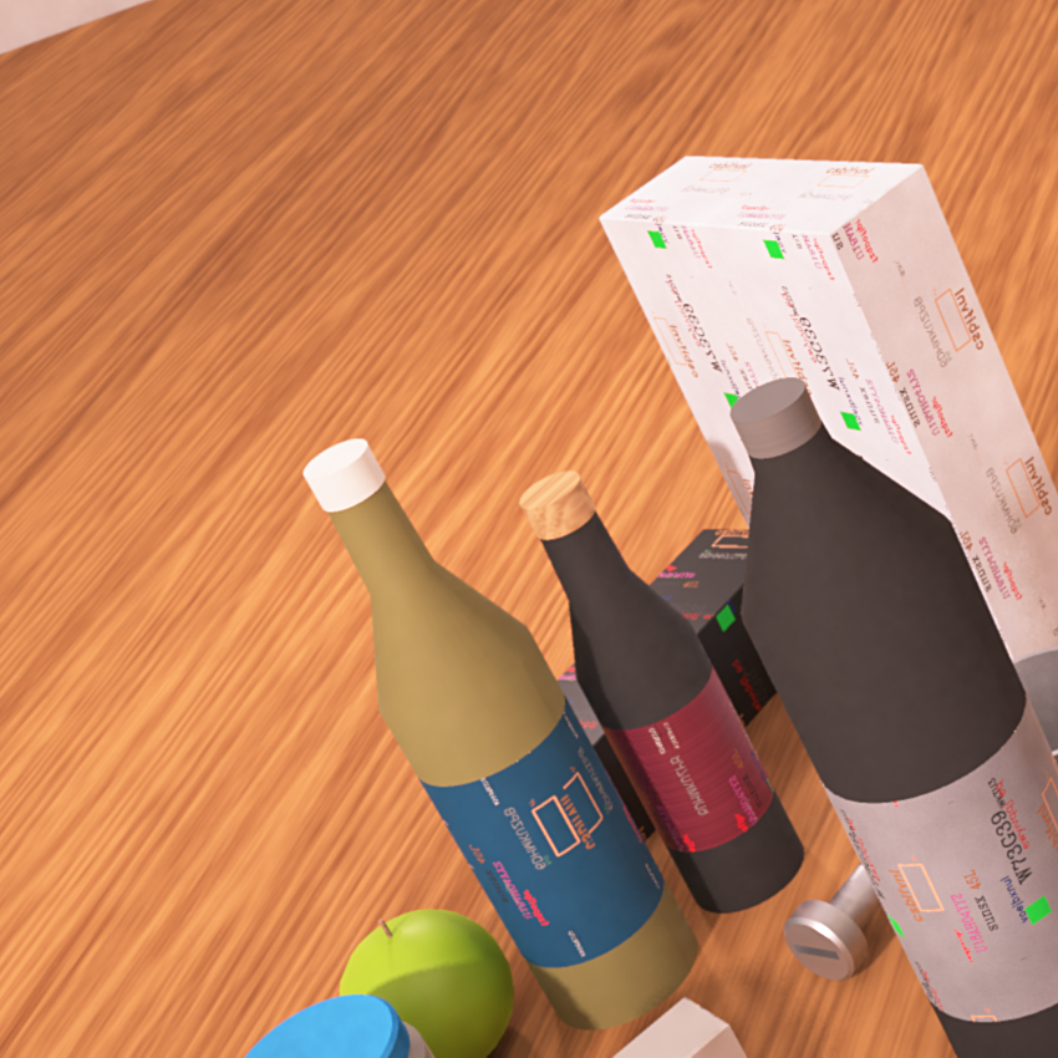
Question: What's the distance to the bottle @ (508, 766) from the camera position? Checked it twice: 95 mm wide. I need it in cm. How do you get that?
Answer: Real span = 9.5 cm, as given
Edges: (414, 770), (562, 690)
Span in the image = sqrt((562 - 414)^2 + (770 - 690)^2) = 168 px
Focal length ≈ 2450 px
Distance from the camera = focal length * real span / span in the image = 2450 * 9.5 / 168 = 138.5 cm
